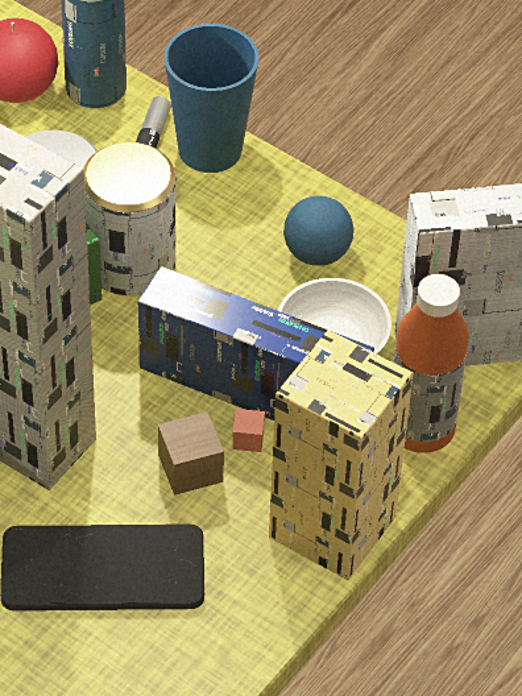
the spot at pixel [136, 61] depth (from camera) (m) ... 3.43
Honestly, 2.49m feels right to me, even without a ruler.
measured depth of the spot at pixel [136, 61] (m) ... 3.43
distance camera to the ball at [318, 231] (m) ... 1.99
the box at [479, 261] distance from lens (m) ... 1.87
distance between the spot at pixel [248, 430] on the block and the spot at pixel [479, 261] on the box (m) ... 0.22
